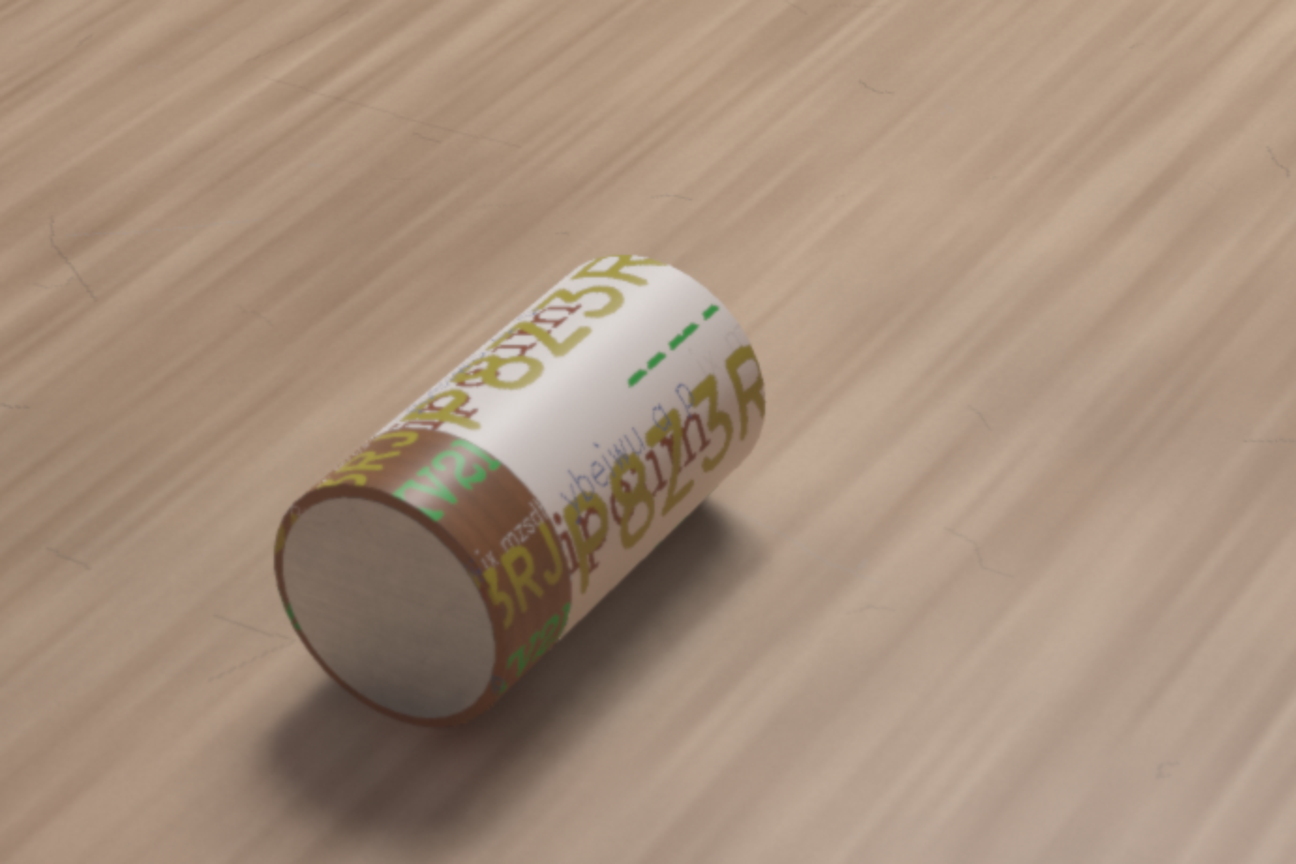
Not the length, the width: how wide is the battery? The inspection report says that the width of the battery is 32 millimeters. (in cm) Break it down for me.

Real size ≈ 3.2 cm (as stated)
There's nothing to calculate: the width is 3.2 cm.
